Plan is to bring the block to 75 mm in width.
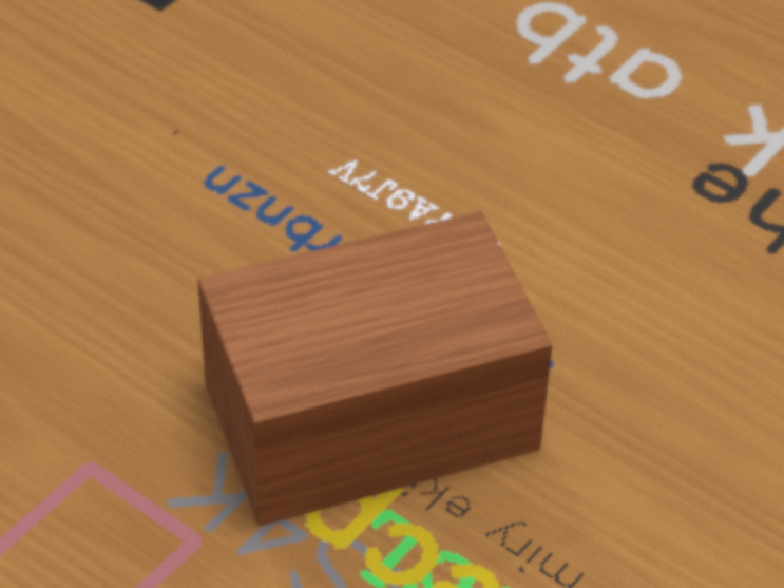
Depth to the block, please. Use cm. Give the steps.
True size: about 5.8 cm
Opposite edges: (213, 406), (537, 318)
Size in the image = sqrt((537 - 213)^2 + (406 - 318)^2) = 336 px
Focal length: about 2090 px
Depth = focal length * true size / size in the image = 2090 * 5.8 / 336 = 36.1 cm
